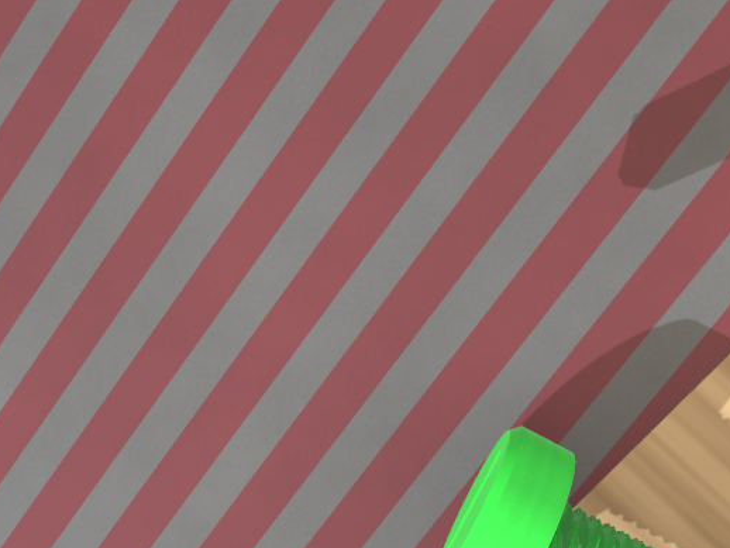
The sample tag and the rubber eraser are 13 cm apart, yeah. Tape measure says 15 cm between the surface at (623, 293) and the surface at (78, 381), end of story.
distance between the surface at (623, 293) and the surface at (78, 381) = 15 cm
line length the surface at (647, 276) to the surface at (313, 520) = 11 cm
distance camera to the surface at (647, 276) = 19 cm
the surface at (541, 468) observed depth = 16 cm
